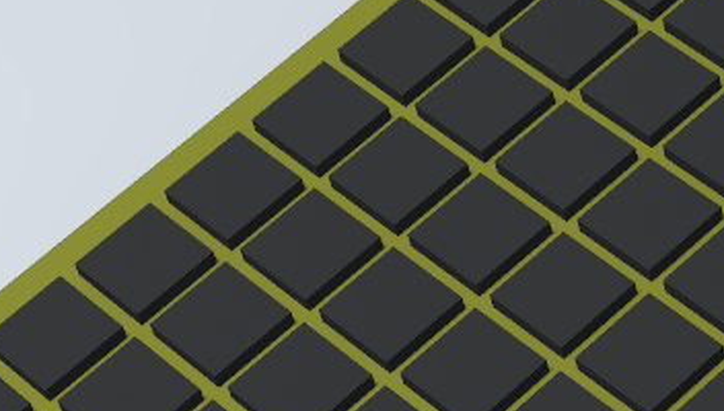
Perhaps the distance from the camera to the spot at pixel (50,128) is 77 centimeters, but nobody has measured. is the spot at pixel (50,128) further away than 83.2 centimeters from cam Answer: No
